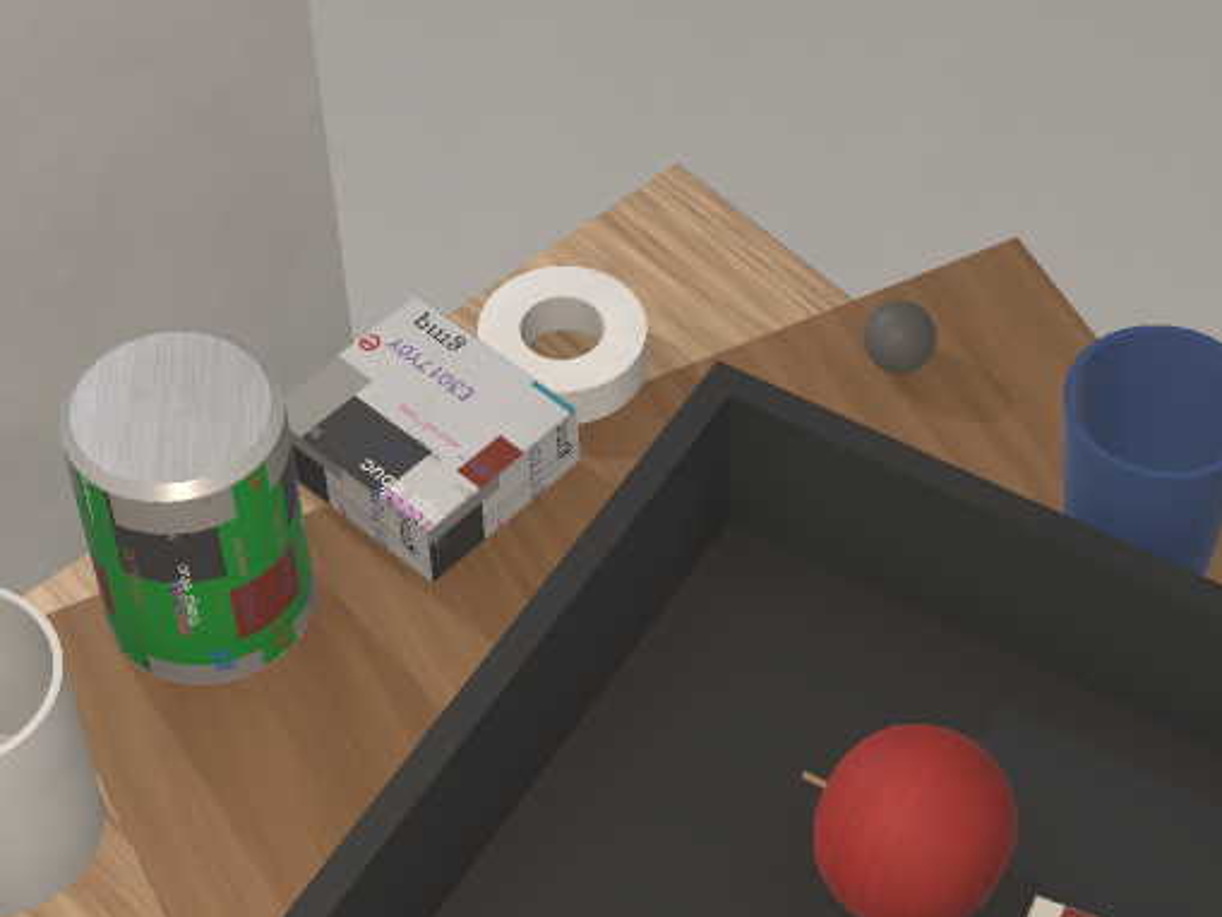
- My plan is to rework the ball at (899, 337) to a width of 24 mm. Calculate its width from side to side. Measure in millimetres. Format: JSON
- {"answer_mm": 27}
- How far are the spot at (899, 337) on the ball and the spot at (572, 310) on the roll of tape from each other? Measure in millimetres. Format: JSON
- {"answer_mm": 126}
